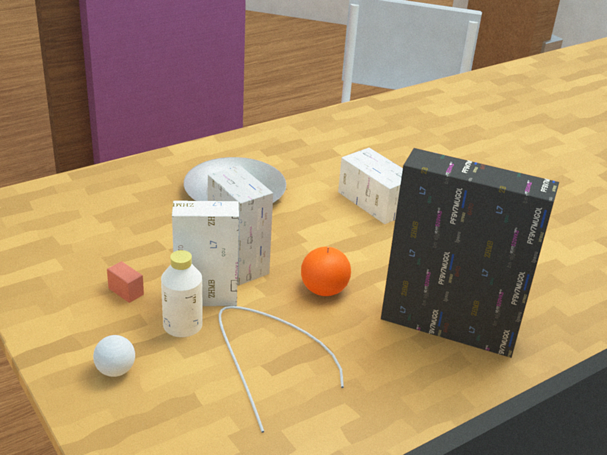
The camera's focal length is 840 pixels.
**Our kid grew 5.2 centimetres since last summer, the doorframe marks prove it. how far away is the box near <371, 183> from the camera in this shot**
approximately 152.3 centimetres

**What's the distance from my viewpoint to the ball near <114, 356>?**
approximately 114.3 centimetres

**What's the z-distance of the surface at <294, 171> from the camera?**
approximately 166.8 centimetres

